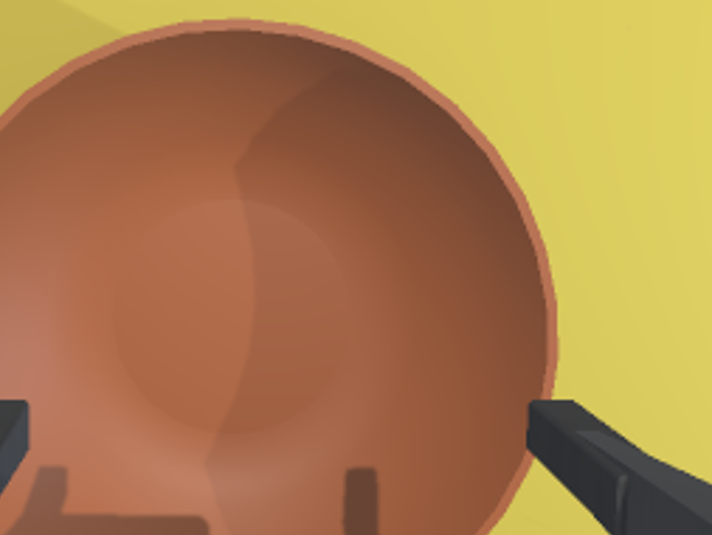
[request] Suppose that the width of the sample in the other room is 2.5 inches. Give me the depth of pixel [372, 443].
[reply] 10.1 inches
